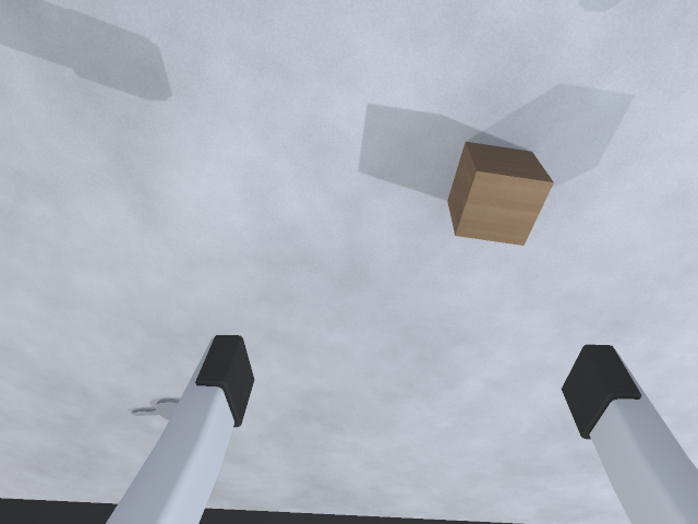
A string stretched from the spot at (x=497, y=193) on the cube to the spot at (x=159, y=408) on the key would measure 29.8 centimetres.
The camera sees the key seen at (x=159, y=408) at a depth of 31.5 centimetres.
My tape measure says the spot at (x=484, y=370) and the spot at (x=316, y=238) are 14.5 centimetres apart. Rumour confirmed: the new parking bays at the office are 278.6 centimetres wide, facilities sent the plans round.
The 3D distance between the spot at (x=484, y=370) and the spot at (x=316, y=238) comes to 14.5 centimetres.
